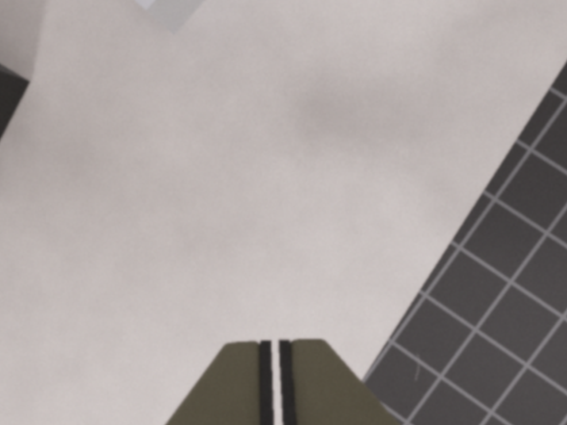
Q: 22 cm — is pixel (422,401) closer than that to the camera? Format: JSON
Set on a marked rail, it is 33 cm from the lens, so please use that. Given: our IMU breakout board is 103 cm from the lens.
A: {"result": false}
